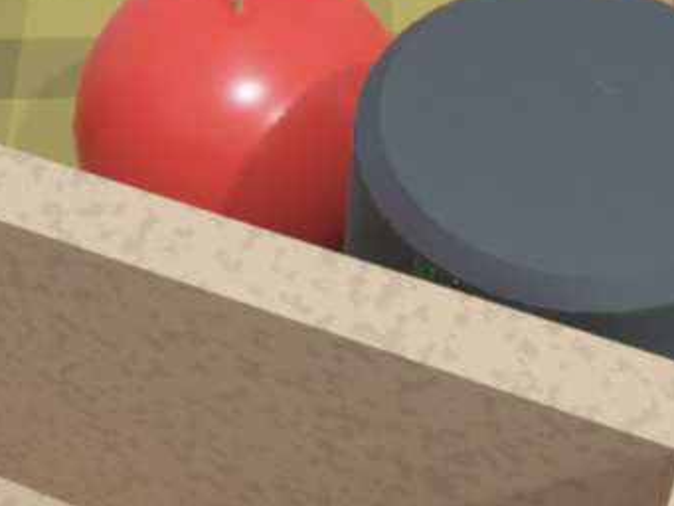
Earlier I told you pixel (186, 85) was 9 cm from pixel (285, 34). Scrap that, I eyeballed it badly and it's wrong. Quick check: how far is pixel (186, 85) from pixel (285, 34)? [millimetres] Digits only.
25
